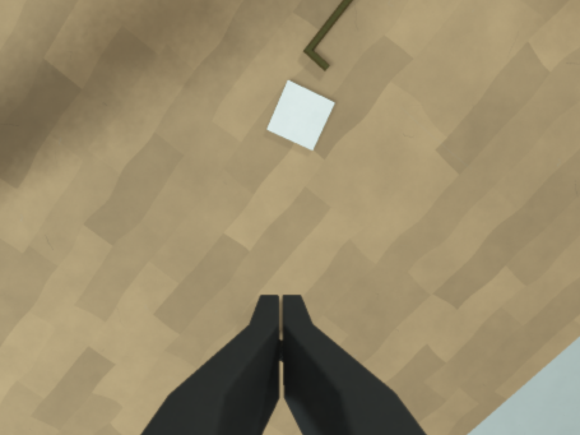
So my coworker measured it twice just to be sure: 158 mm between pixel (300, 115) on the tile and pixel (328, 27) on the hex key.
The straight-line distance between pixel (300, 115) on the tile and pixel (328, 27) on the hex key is 158 mm.
